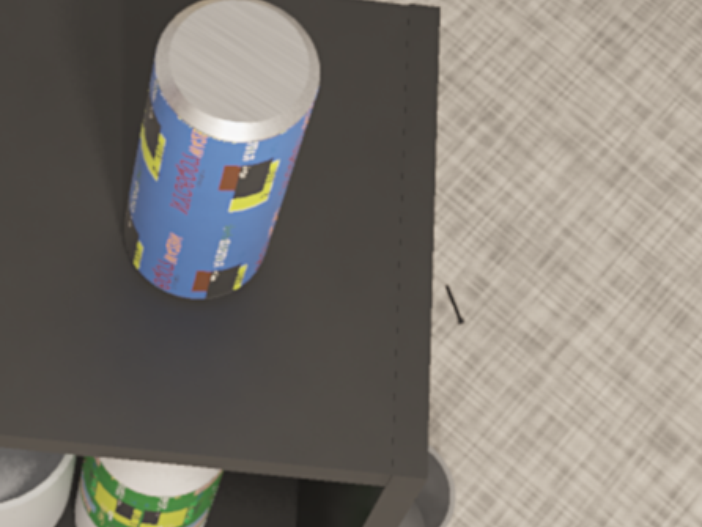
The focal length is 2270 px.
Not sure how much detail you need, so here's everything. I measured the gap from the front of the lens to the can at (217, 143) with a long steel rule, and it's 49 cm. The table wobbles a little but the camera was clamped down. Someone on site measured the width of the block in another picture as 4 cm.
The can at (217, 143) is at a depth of 49 cm.
